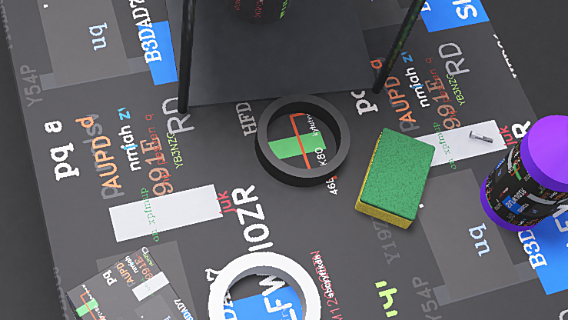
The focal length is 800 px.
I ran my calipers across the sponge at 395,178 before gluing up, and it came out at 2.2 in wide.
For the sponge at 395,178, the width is 2.2 in.
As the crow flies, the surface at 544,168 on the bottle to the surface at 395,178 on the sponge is 5.5 in.
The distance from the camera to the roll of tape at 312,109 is 31.3 in.
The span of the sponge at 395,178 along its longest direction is 3.4 in.
